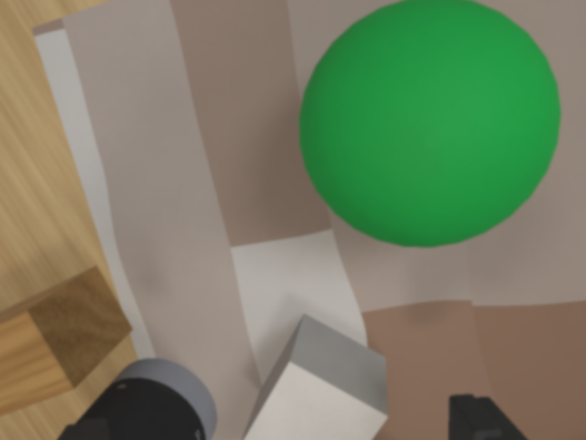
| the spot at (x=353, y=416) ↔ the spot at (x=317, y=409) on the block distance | 1.2 cm. |
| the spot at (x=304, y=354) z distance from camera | 16.2 cm. |
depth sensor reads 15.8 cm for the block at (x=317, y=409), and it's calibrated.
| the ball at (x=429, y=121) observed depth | 9.7 cm. |
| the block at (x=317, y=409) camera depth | 15.8 cm. |
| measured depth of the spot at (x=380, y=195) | 10.6 cm. |
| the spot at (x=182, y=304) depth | 19.7 cm. |
